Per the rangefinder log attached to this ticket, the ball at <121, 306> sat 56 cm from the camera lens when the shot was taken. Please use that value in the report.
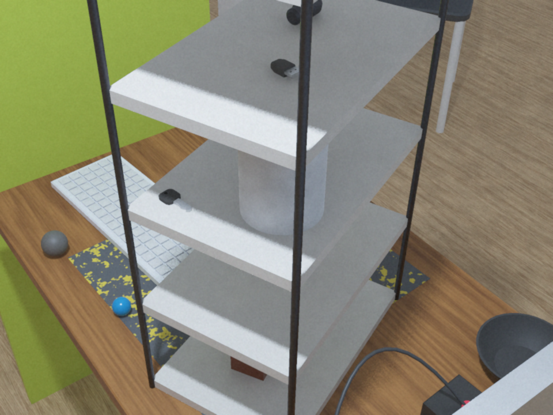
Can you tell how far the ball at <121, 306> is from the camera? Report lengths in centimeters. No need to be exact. 56 cm.
